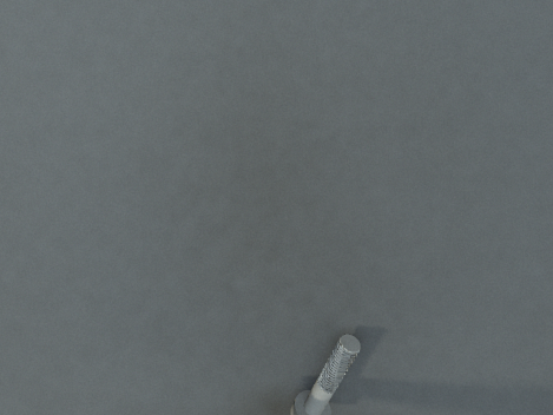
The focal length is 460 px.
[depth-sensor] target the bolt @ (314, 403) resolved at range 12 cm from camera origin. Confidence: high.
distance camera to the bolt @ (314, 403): 12 cm.
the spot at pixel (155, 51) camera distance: 7 cm.
